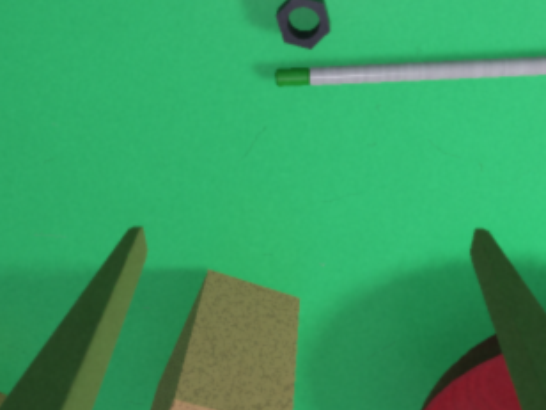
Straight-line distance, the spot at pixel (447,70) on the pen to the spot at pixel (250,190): 11 cm.
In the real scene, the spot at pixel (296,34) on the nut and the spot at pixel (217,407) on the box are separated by 16 cm, point to point.
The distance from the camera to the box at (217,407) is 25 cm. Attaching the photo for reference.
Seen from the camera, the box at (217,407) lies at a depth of 25 cm.
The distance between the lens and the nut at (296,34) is 22 cm.
